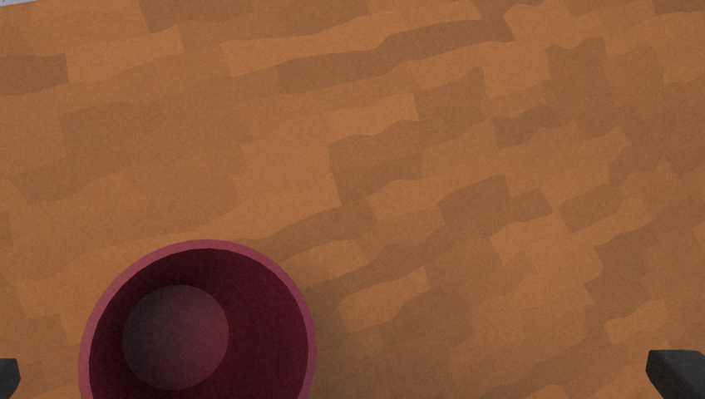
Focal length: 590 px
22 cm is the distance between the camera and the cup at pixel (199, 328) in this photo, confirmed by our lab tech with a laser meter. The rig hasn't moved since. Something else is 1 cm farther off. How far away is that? That comes to 23 cm.
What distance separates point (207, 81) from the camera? Depth: 23.7 cm.
